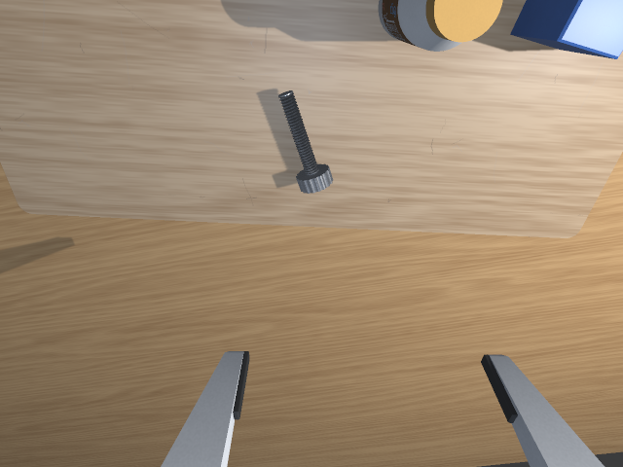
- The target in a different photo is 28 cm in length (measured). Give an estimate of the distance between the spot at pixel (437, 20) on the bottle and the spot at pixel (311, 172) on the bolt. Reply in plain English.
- That's roughly 14.8 cm.
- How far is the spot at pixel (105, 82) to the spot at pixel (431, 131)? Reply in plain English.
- The distance is about 25.5 cm.
